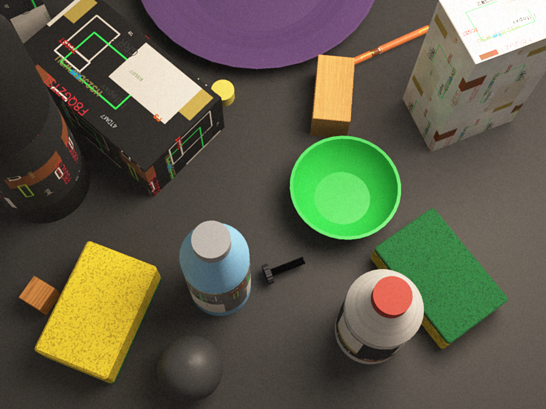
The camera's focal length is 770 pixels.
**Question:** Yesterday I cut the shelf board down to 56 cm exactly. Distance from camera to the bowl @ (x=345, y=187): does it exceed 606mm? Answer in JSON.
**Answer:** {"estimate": true}

